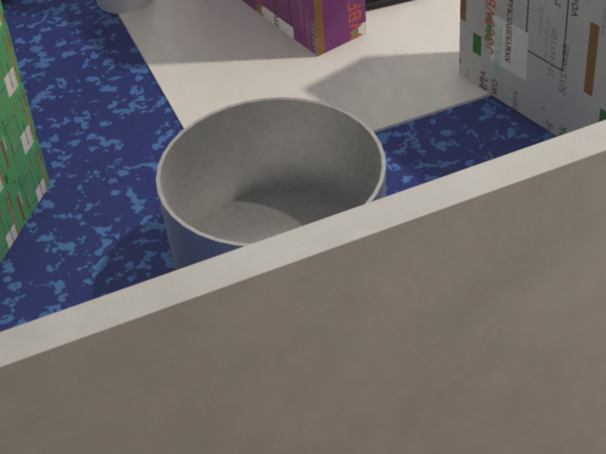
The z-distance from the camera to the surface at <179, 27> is 124.9 cm.
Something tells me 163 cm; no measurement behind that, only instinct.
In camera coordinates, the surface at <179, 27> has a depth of 124.9 cm.
